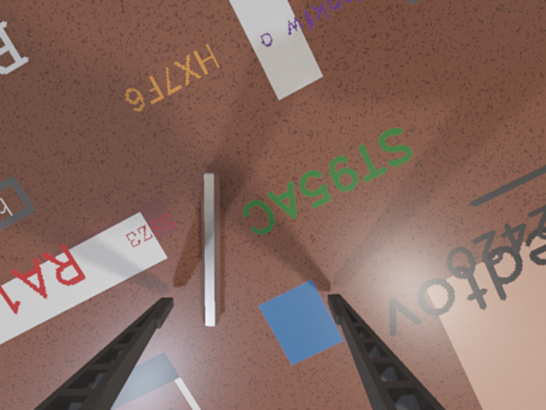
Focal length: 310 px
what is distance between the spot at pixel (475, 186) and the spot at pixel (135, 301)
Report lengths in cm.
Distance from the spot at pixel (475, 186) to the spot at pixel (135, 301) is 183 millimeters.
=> 18.3 centimetres.
